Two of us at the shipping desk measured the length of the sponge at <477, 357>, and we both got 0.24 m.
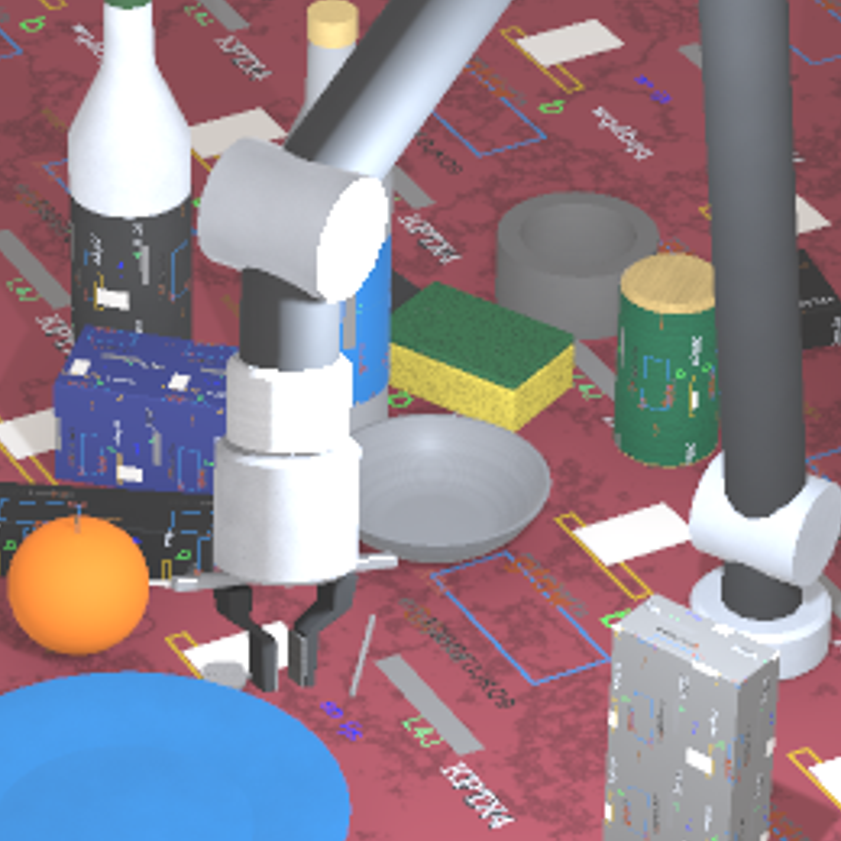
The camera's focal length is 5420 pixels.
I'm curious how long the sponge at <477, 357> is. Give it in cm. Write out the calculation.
Actual span ≈ 24.0 cm (given)
There's nothing to calculate: the length is 24.0 cm.
